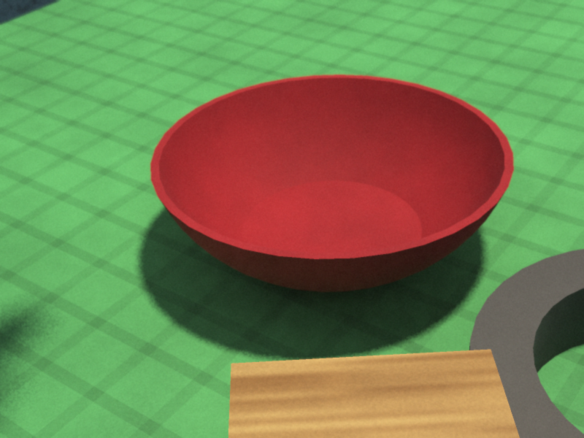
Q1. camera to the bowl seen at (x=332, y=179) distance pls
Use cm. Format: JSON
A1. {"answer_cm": 34.5}

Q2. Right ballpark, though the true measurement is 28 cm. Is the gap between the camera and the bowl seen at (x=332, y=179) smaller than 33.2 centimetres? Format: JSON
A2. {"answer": true}

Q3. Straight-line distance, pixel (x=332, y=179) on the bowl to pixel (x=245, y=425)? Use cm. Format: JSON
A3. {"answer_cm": 14.6}

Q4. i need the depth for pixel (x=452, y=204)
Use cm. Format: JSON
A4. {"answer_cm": 25.3}

